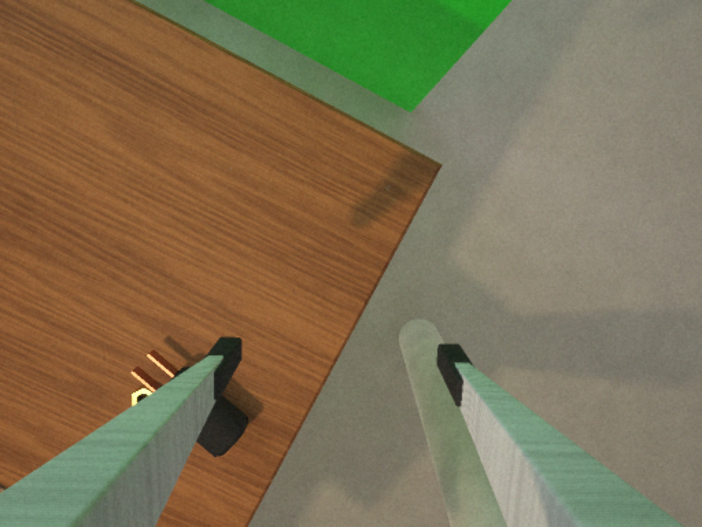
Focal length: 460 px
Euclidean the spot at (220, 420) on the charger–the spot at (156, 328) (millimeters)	59
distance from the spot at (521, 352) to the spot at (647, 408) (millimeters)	332
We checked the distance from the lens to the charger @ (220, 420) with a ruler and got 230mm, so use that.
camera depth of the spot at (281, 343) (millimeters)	243
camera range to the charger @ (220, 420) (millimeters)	230
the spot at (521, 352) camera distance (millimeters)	1047
